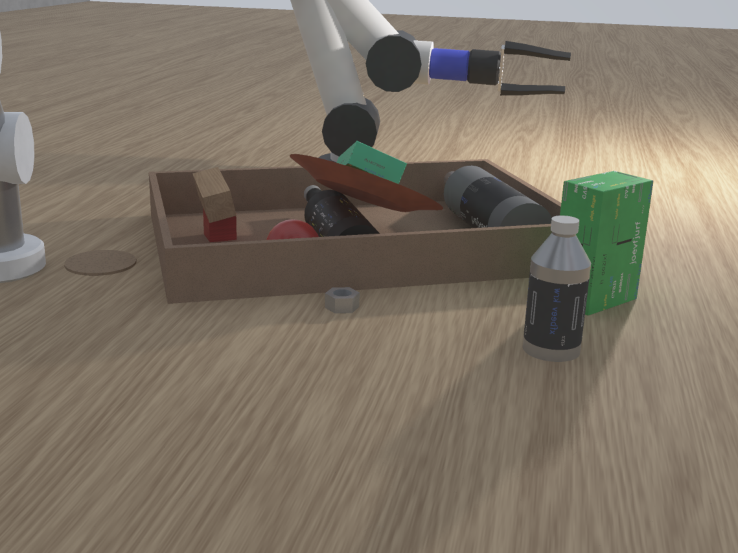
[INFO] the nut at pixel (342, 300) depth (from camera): 115.5 centimeters
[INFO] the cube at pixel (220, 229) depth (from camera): 140 centimeters
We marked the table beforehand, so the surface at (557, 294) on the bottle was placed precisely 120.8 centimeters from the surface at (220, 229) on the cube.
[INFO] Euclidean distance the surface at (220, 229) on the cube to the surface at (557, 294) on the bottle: 120.8 centimeters
